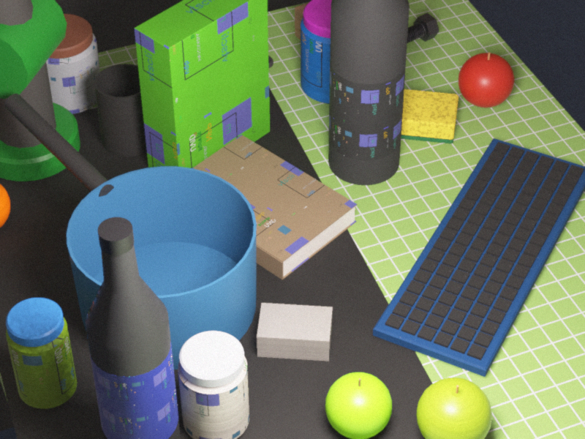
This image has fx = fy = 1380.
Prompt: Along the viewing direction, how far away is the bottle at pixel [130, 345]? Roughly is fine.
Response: Approximately 1.2 meters.

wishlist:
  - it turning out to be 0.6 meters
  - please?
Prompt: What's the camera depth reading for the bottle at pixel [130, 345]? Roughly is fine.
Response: Approximately 1.2 meters.

